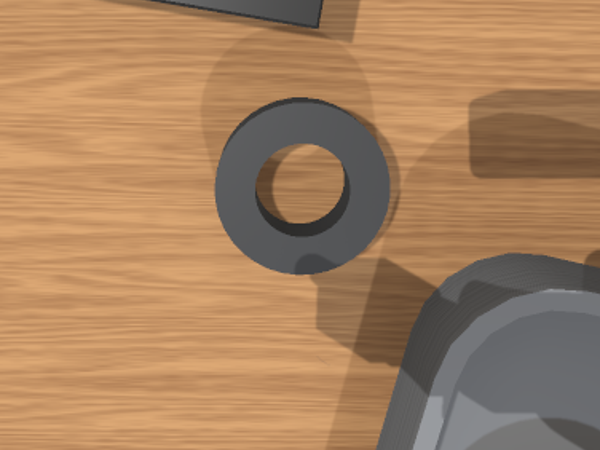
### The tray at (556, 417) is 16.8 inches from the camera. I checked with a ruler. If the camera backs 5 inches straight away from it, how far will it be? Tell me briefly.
That comes to 21.8 inches.

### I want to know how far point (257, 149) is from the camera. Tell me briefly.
That's 14.3 inches.

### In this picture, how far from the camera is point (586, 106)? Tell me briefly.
That's 15.4 inches.

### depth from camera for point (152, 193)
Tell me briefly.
That's 15.4 inches.

